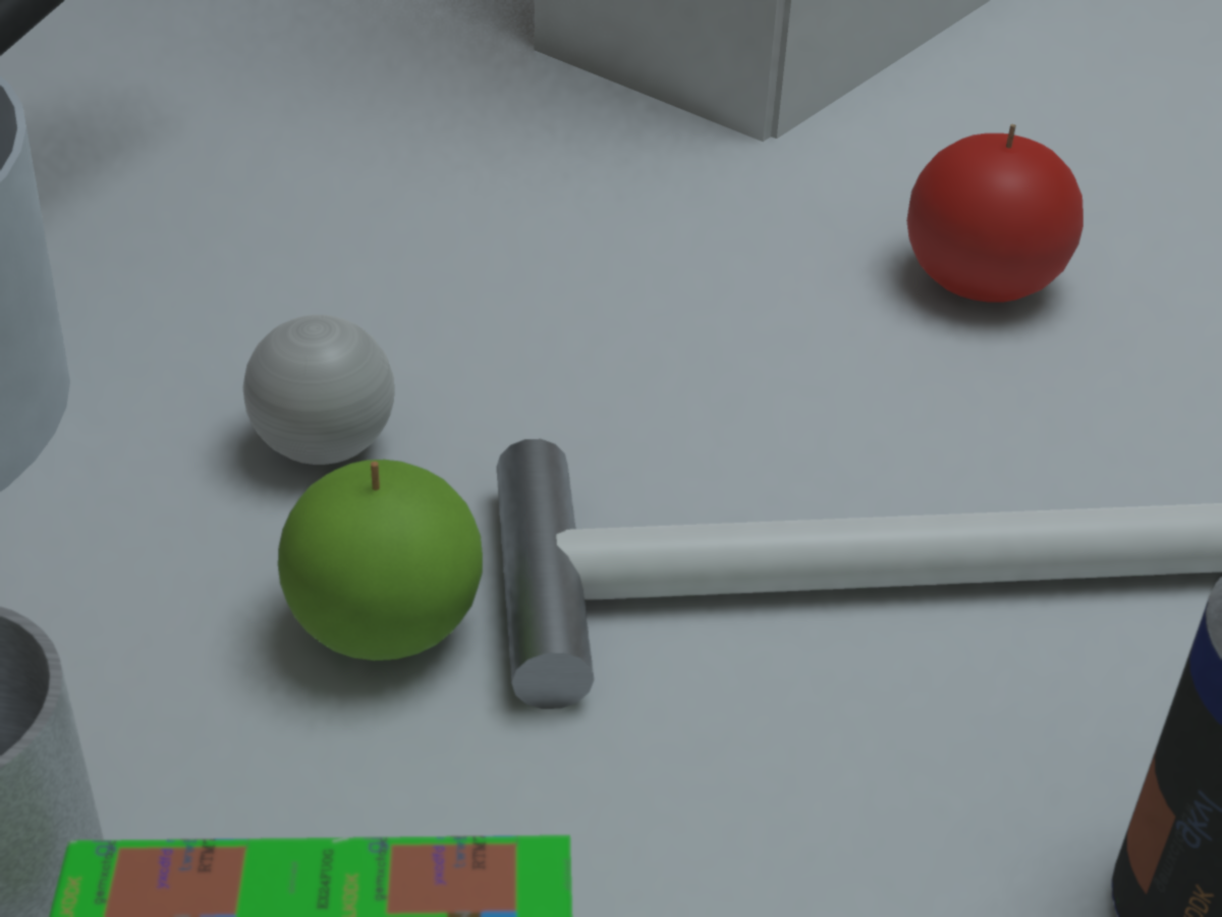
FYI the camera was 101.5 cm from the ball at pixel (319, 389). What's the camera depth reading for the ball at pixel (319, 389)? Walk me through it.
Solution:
Distance ≈ 101.5 cm (from the question)
There's nothing to calculate: the depth is 101.5 cm.
